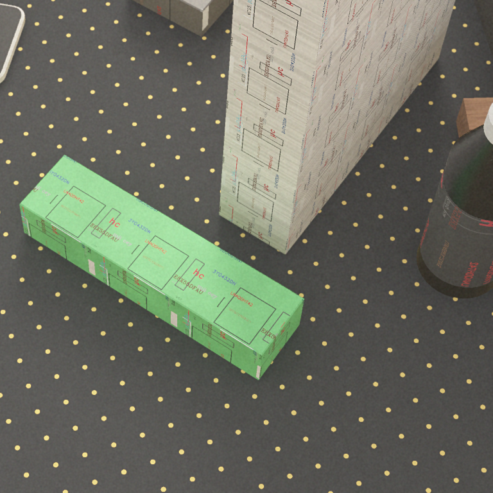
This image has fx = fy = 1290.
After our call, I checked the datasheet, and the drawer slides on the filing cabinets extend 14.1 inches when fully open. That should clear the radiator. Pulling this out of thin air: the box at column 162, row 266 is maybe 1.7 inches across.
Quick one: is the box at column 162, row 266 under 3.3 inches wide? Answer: Yes.
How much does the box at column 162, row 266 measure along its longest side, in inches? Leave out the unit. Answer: 7.5
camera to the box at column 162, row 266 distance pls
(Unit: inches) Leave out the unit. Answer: 32.2
